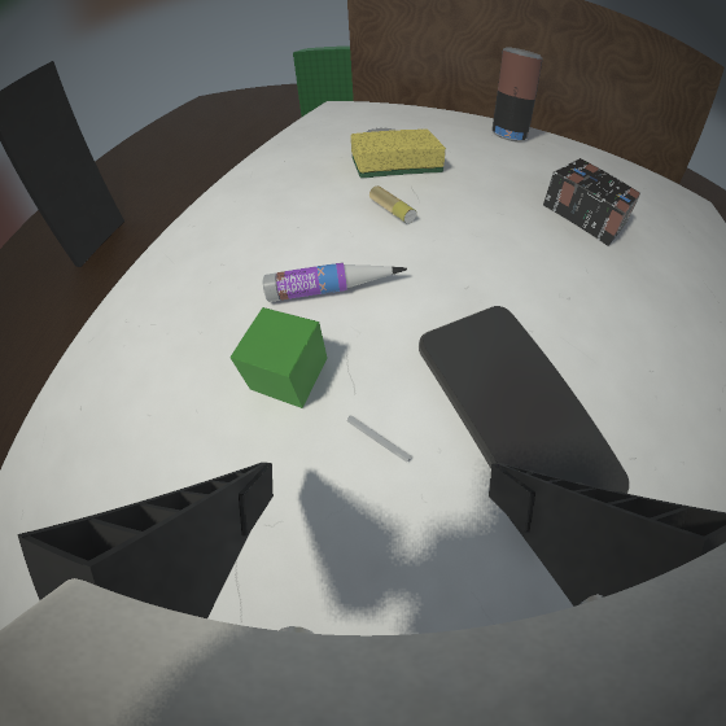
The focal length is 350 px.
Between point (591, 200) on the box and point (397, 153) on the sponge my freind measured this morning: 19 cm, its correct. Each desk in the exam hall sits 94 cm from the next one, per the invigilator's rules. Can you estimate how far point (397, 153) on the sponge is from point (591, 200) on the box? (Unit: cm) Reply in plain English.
Taking depth into account, point (591, 200) on the box and point (397, 153) on the sponge are 19 cm apart.

